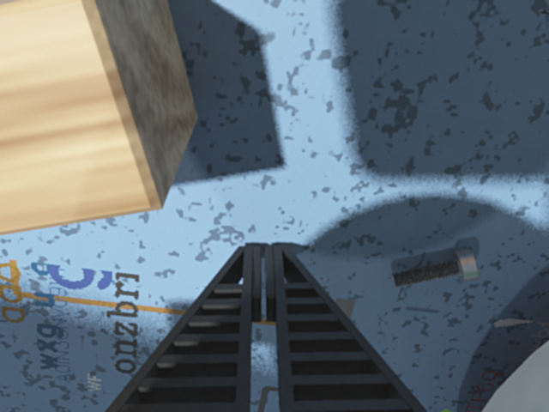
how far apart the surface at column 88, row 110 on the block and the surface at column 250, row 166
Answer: 52 millimeters
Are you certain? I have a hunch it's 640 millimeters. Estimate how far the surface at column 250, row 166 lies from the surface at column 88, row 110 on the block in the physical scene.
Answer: 52 millimeters
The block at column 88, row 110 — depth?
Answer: 61 millimeters
